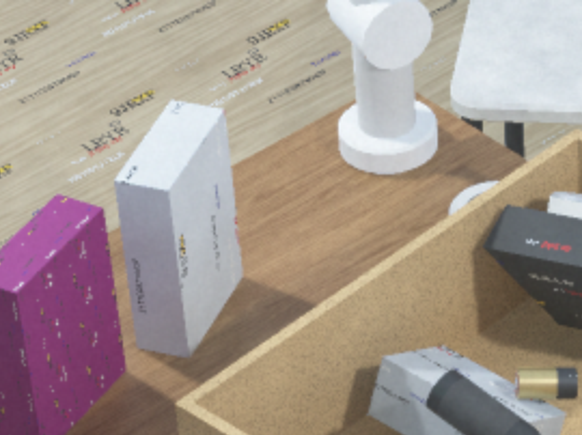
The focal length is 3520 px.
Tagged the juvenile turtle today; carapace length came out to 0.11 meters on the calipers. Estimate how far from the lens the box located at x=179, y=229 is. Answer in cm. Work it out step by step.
True size ≈ 25.9 cm
Edge pixels: (165, 111), (192, 351)
Size in pixels = √((192 − 165)² + (351 − 111)²) = 242 px
Depth = focal length × true size ÷ size in pixels = 3520 × 25.9 ÷ 242 = 376.7 cm
